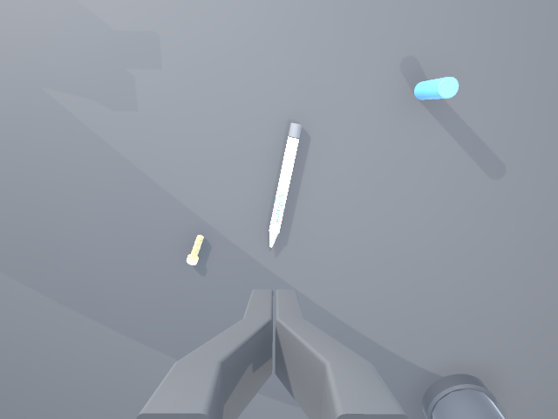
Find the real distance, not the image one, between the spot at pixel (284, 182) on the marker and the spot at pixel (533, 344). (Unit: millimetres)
379

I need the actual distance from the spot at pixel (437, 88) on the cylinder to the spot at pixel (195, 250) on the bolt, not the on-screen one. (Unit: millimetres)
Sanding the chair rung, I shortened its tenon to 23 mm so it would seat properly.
289

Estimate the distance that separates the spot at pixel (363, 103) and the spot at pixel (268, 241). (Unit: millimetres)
180

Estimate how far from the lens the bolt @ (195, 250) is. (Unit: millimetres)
380

